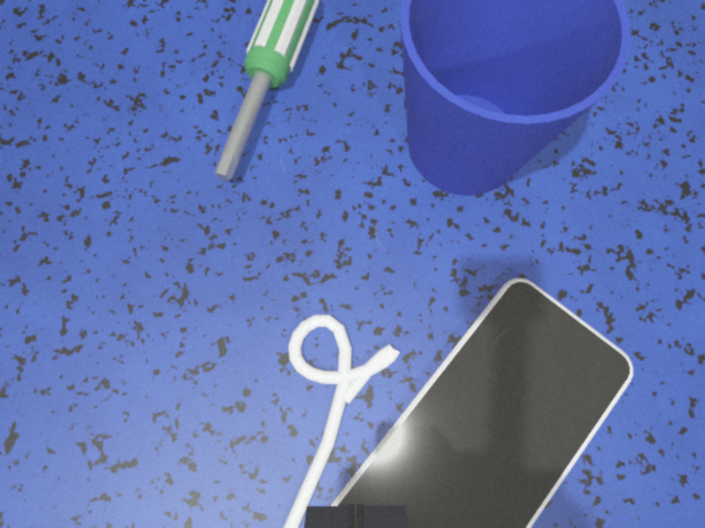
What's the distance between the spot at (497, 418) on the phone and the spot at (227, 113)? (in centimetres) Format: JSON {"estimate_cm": 20}
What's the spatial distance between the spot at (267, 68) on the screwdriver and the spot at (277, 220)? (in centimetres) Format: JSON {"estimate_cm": 7.5}
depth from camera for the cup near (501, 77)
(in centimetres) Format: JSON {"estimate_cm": 27.7}
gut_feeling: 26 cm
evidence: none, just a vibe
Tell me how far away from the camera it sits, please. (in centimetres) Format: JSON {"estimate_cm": 27.7}
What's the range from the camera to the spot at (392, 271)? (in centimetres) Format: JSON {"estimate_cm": 27.1}
